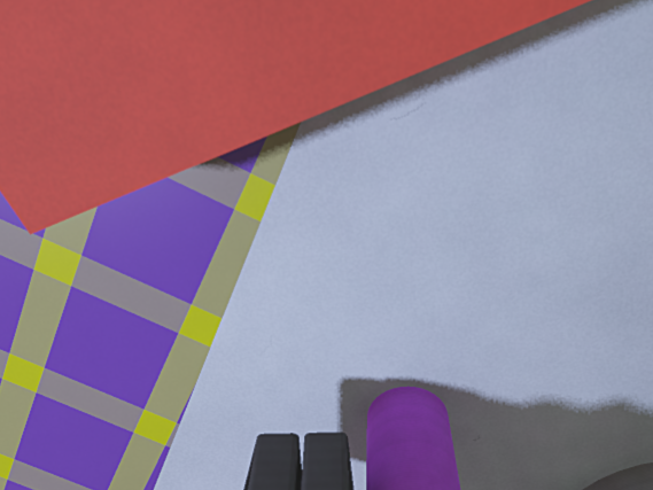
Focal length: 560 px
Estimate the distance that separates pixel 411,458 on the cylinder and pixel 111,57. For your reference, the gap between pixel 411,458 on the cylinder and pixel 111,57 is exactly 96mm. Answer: 96mm
